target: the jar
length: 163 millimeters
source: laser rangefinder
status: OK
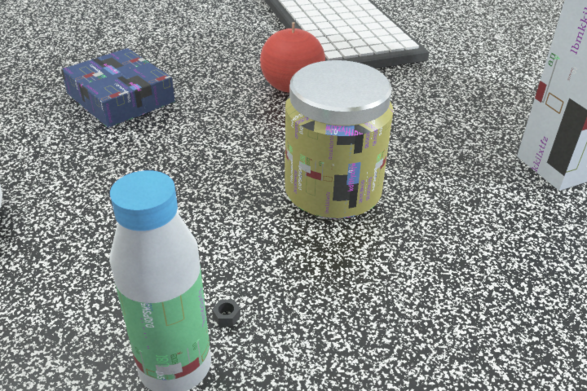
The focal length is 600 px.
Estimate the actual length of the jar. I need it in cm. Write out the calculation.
Actual size = 16.3 cm, as given
There's nothing to calculate: the length is 16.3 cm.
